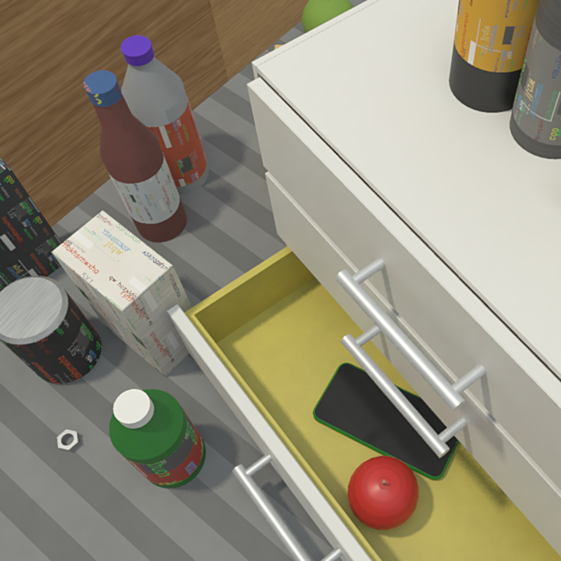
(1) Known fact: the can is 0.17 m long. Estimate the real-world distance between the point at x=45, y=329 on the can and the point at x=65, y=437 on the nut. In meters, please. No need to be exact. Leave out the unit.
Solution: 0.18
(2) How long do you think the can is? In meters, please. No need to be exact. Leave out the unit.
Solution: 0.17
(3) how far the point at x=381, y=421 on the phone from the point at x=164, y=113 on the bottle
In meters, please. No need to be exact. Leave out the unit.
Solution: 0.56
